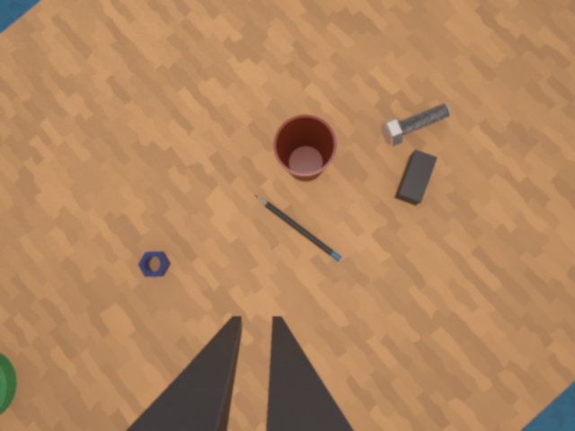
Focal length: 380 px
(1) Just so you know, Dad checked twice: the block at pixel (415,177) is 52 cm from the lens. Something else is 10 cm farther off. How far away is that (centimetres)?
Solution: 62 cm
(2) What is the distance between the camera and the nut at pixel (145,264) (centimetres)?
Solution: 54.7 cm
